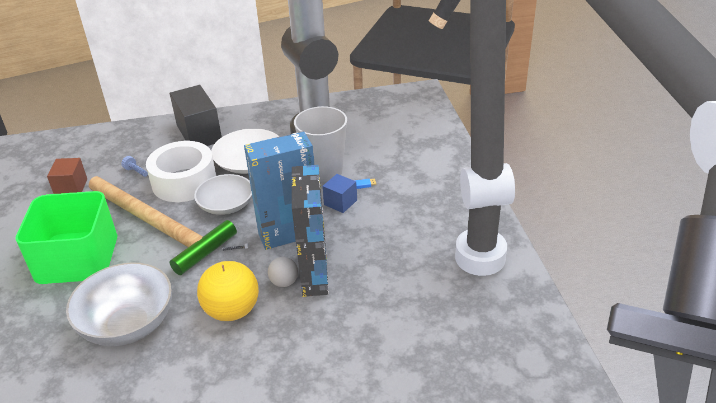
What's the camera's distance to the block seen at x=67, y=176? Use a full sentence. The distance from the camera to the block seen at x=67, y=176 is 117.9 centimetres.
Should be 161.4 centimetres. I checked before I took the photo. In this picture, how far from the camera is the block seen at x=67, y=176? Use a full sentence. Relative to the camera, the block seen at x=67, y=176 sits at a depth of 161.4 centimetres.
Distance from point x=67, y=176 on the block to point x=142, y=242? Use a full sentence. A string stretched from point x=67, y=176 on the block to point x=142, y=242 would measure 25.8 centimetres.
